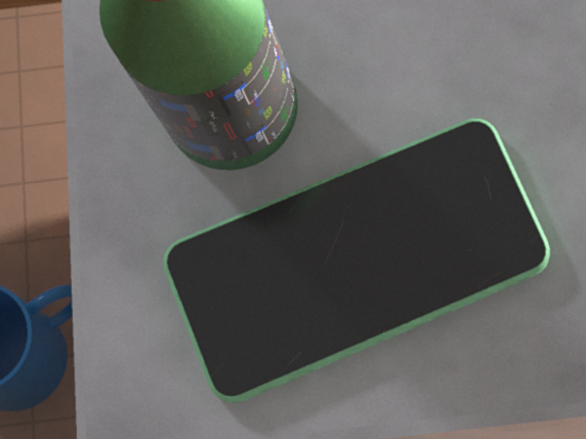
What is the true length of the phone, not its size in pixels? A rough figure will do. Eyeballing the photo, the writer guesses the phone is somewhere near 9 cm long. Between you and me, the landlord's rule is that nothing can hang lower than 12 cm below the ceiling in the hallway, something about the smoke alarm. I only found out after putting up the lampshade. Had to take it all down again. 16 cm
